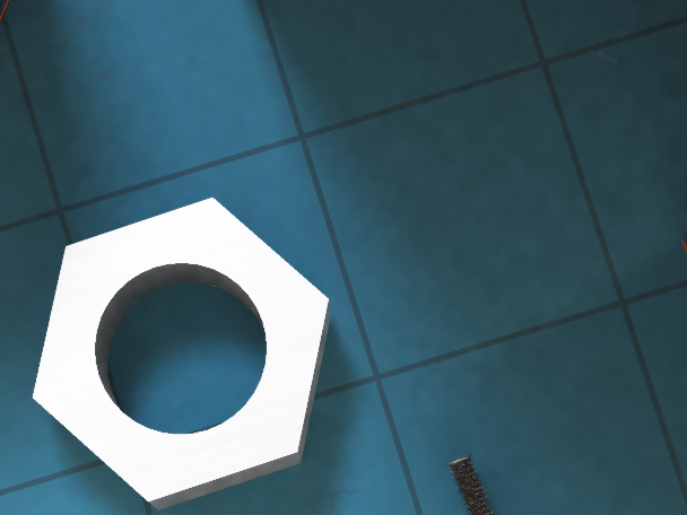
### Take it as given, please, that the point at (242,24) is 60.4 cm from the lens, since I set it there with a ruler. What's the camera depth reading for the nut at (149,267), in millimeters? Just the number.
569

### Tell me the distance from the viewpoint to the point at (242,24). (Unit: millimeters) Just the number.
604

